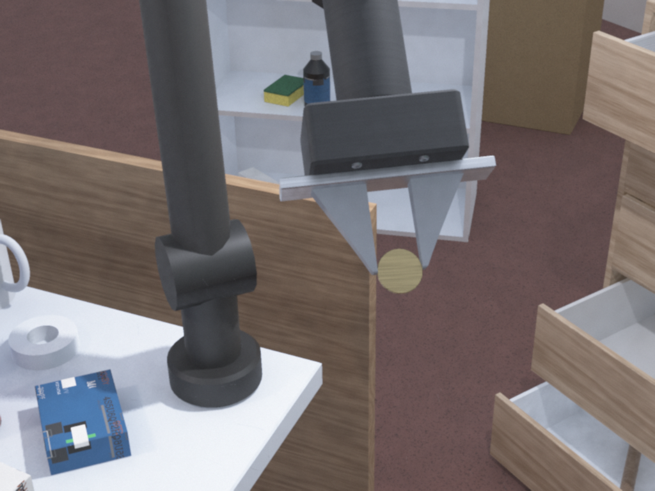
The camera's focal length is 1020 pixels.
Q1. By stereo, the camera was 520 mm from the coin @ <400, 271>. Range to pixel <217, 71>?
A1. 2714 mm.

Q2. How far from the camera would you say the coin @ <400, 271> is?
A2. 520 mm.

